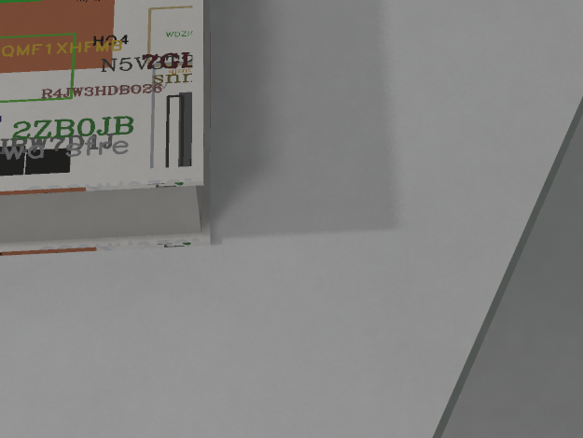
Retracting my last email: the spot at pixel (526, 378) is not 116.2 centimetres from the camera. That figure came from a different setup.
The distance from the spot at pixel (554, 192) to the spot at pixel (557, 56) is 38.6 centimetres.
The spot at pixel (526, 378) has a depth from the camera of 72.9 centimetres.
